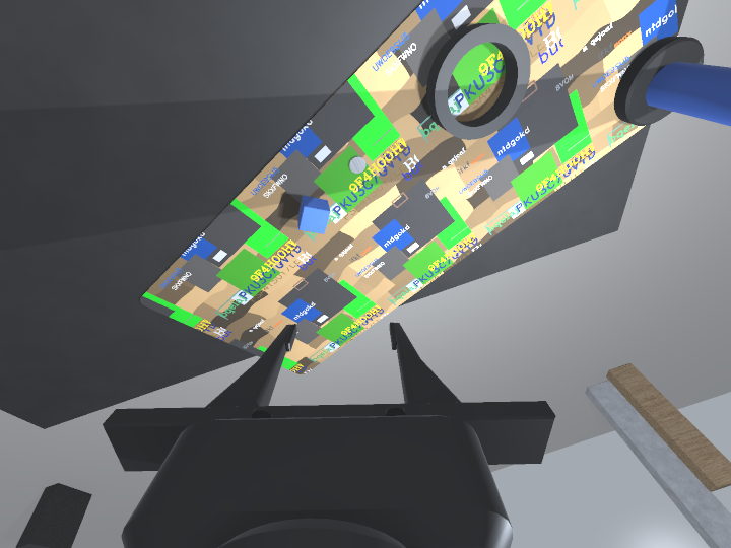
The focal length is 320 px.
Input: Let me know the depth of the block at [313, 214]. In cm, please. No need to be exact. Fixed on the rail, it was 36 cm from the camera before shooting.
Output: 36 cm
